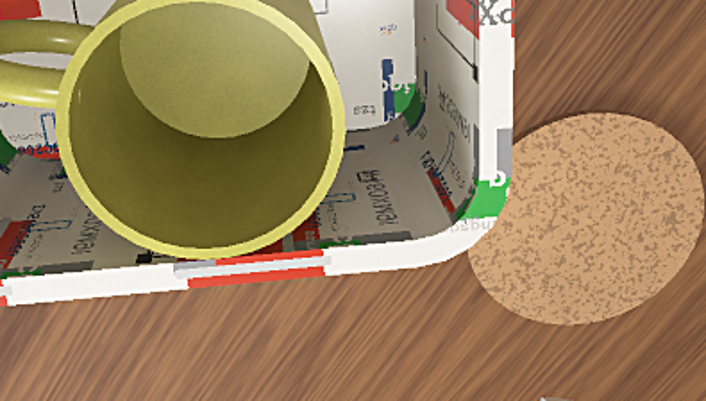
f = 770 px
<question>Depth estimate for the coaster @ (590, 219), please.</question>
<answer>About 11.5 in from the camera.</answer>
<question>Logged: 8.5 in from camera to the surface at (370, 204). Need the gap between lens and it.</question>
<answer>The depth is 8.5 in.</answer>
